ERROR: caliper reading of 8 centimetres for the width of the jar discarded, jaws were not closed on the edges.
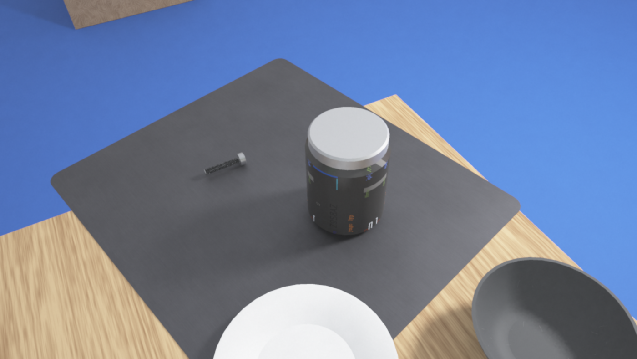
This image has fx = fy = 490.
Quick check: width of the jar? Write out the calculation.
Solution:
Depth ≈ 47.9 cm
Opposite edges: (306, 171), (388, 171)
Apparent size = 388 - 306 = 82 px
True size = depth × apparent size / focal length = 47.9 × 82 / 490 = 8.0 cm
